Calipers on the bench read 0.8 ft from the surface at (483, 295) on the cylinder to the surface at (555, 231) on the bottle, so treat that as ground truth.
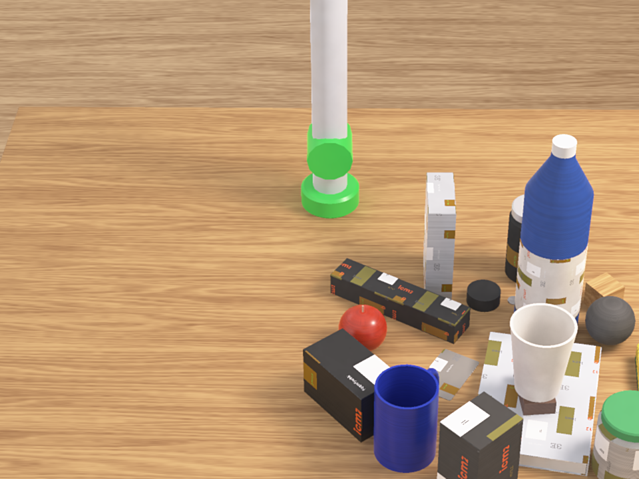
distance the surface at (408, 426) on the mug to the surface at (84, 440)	1.6 ft.
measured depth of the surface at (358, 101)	14.6 ft.
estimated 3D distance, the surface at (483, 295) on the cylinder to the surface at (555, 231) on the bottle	0.8 ft.
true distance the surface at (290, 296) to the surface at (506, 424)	1.8 ft.
